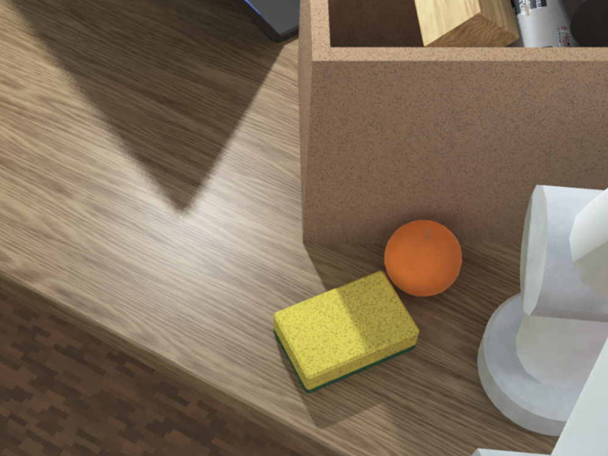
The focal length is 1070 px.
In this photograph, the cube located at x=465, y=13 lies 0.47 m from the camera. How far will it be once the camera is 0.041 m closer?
Going by the figure you gave, it's 0.429 m.
